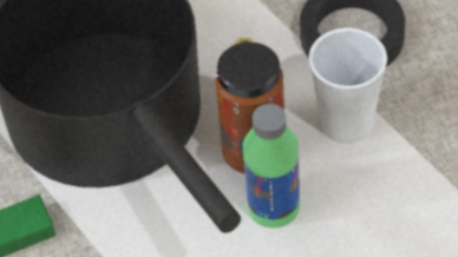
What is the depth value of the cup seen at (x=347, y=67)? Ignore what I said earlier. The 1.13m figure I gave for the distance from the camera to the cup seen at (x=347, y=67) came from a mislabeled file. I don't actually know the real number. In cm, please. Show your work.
True size ≈ 6.2 cm
Edge pixels: (314, 86), (380, 86)
Size in pixels = 380 − 314 = 66 px
Focal length ≈ 1480 px
Depth = focal length × true size / size in pixels = 1480 × 6.2 / 66 = 139.0 cm
